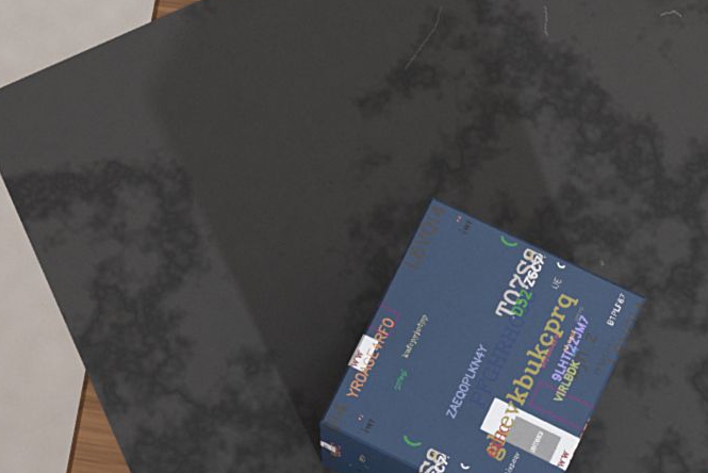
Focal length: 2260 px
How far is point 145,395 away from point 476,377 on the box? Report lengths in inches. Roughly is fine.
~6 inches.
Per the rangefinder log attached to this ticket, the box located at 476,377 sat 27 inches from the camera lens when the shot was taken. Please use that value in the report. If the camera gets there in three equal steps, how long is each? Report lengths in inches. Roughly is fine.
9 inches.
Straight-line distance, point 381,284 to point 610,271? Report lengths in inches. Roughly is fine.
~3 inches.
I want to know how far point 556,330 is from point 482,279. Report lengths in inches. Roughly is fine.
~1 inch.
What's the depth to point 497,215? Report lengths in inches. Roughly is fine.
~32 inches.
